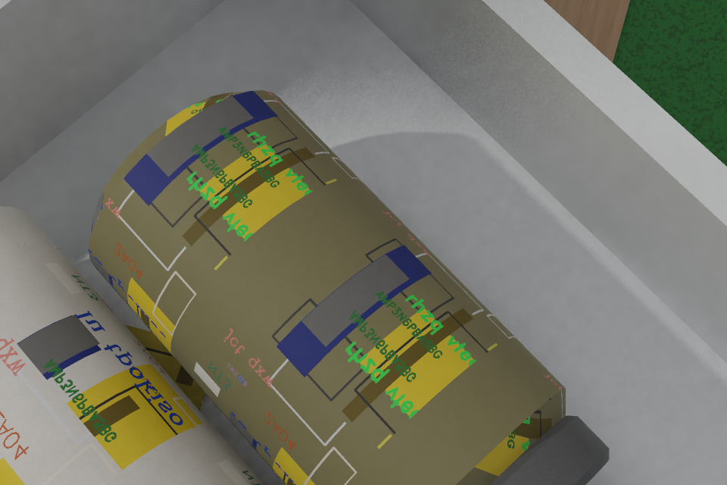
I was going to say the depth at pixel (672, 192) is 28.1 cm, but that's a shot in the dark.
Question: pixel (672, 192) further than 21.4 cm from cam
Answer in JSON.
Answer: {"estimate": true}

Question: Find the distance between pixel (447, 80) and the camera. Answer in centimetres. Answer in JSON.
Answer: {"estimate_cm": 36}

